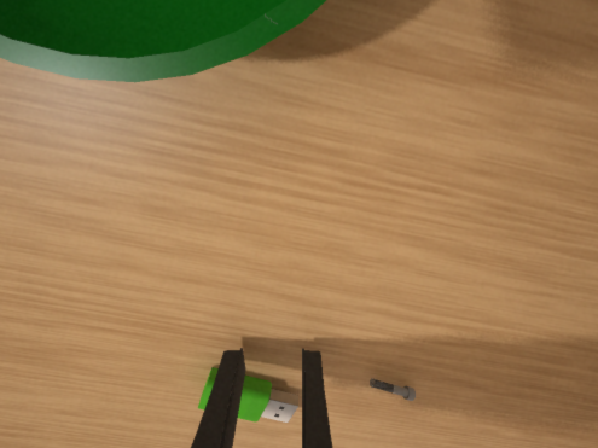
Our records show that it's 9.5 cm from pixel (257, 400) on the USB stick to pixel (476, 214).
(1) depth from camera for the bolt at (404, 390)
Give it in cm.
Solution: The camera is 11.3 cm from the bolt at (404, 390).
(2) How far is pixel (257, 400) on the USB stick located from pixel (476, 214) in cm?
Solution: I get 9.5 cm.
